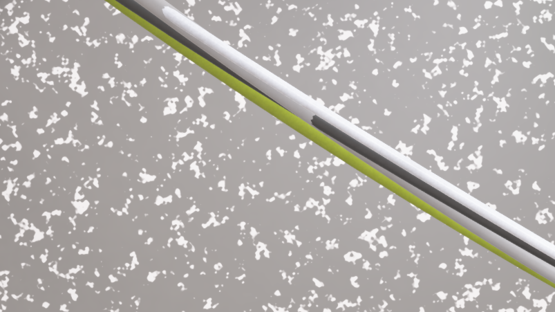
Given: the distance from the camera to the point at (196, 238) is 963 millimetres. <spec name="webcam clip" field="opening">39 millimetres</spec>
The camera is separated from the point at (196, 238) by 963 millimetres.
